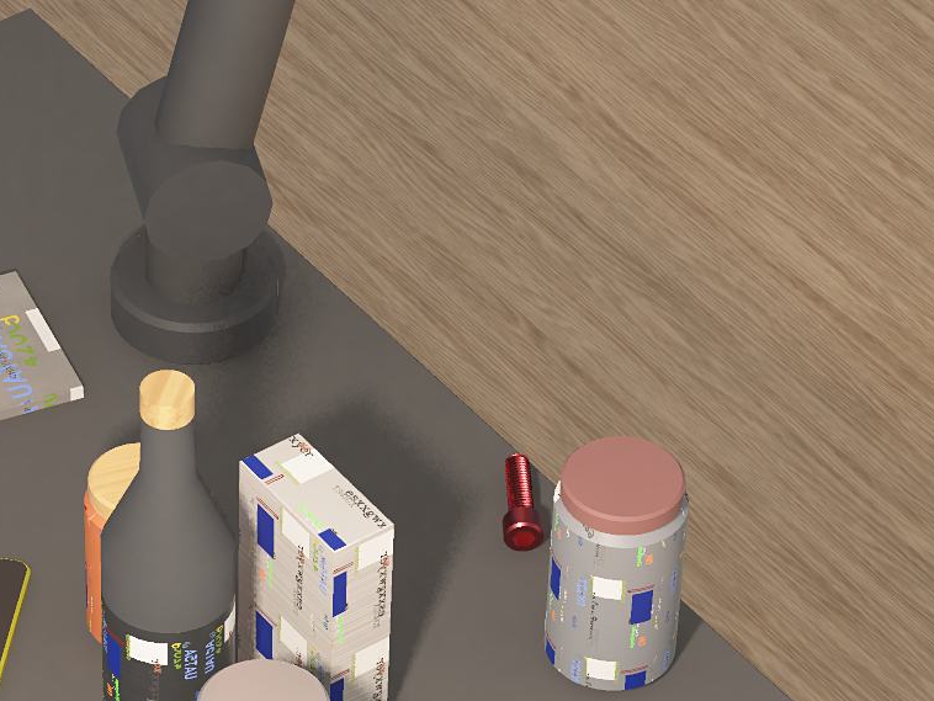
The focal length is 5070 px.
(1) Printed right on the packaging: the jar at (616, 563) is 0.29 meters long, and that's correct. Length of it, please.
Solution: It's 0.29 meters long.
